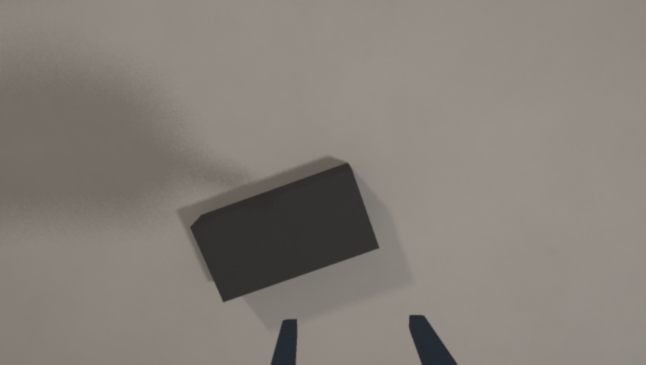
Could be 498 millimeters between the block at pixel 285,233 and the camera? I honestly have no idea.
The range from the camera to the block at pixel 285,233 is 243 millimeters.
